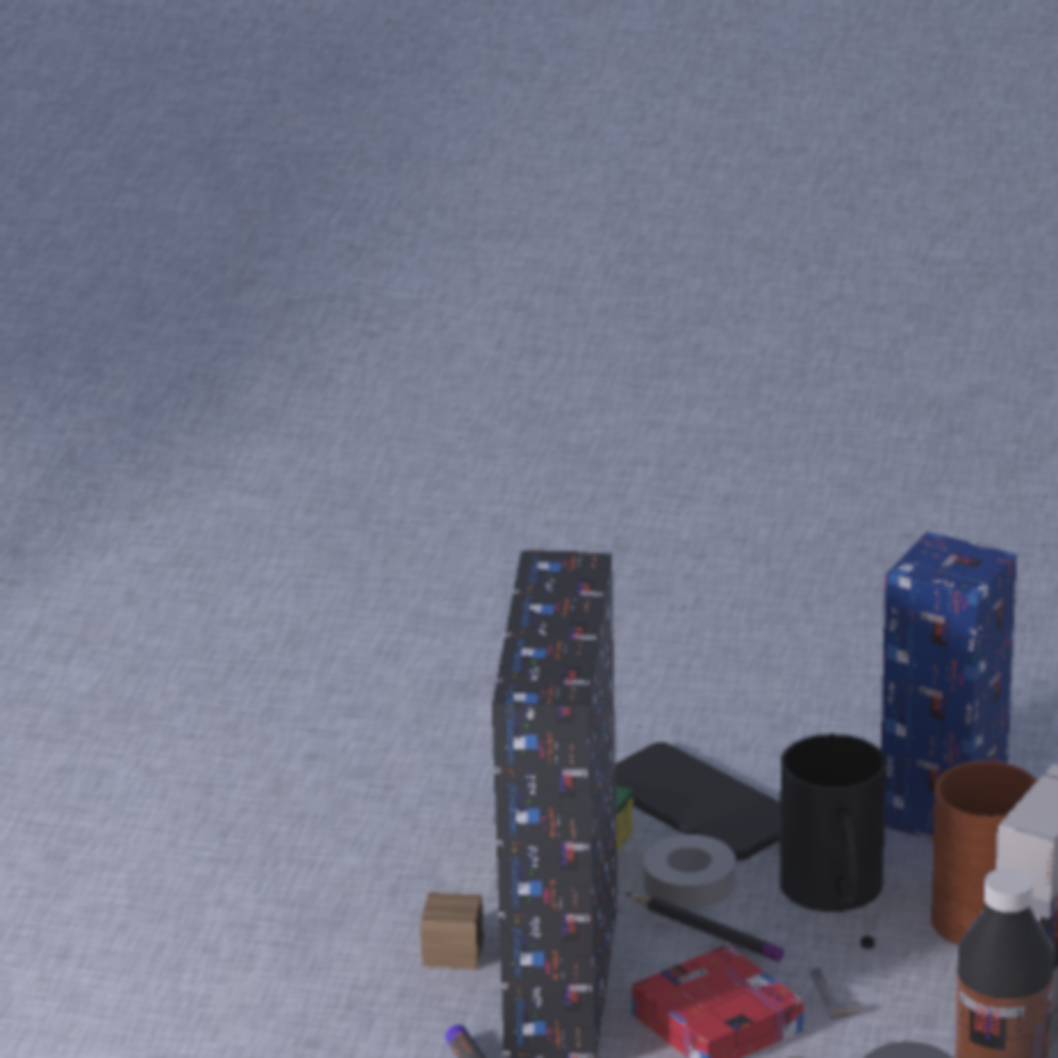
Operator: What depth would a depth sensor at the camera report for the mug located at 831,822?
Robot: About 10.3ft.
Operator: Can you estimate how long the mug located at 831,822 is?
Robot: About 0.4ft.
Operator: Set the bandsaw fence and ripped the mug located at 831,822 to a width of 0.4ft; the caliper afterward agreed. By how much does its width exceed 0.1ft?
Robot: 0.3ft.
